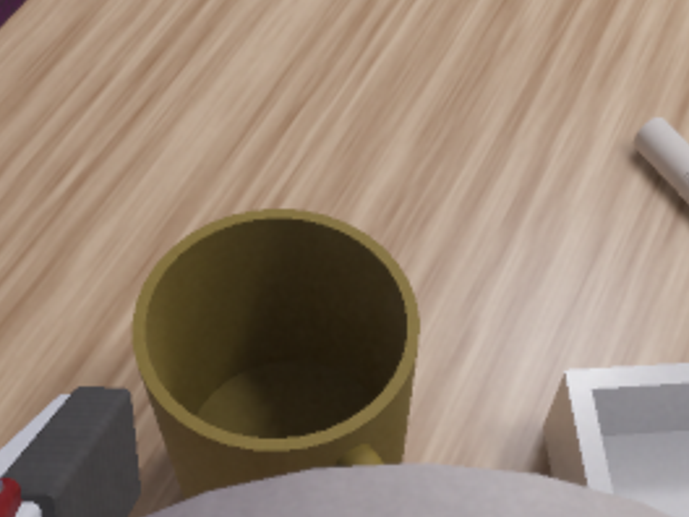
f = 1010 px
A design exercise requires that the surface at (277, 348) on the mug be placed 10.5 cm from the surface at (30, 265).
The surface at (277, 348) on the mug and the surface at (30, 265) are 9.3 cm apart.
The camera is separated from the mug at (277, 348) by 31.8 cm.
